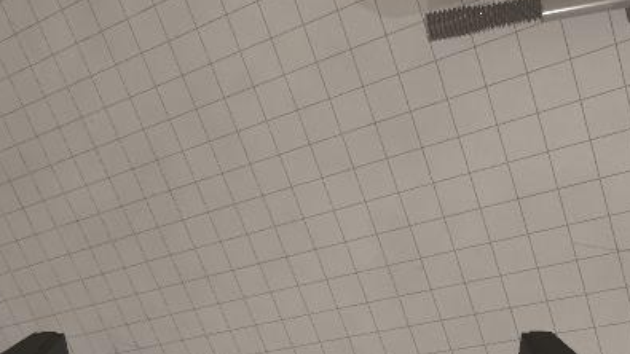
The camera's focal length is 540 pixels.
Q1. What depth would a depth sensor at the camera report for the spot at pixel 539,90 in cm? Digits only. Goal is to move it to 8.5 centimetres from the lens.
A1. 14.9

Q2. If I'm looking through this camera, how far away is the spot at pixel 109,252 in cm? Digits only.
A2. 21.8

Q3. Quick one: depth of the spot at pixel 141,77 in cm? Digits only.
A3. 19.3

